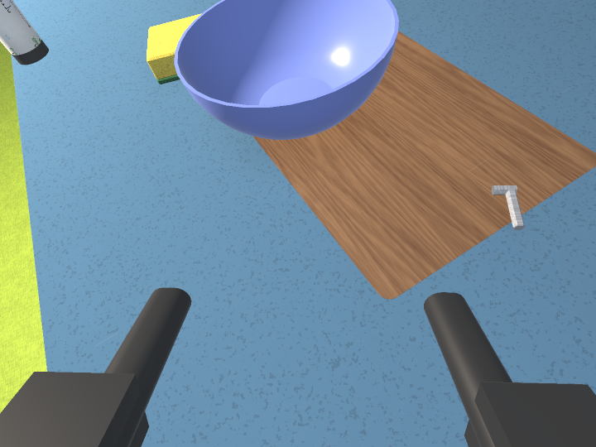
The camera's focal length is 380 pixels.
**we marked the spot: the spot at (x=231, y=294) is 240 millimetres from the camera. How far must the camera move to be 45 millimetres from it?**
195 millimetres.

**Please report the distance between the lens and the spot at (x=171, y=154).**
320 millimetres.

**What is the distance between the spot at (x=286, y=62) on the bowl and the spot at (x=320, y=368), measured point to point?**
269 millimetres.

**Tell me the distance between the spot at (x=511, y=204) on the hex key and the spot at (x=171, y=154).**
257 millimetres.

